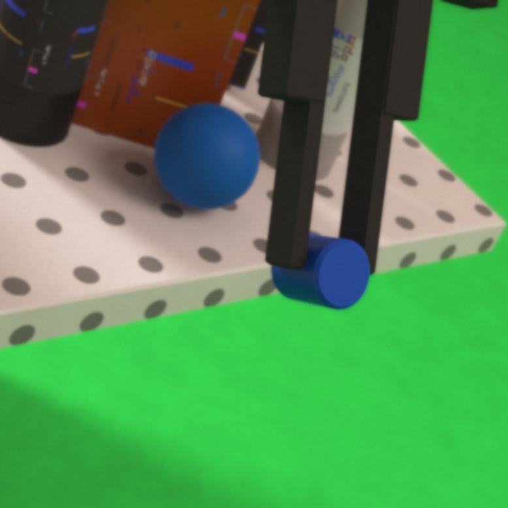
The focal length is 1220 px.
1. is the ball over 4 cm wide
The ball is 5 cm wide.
Yes
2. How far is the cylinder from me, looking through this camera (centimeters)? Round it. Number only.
33
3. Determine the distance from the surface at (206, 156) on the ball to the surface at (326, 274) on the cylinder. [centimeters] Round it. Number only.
25
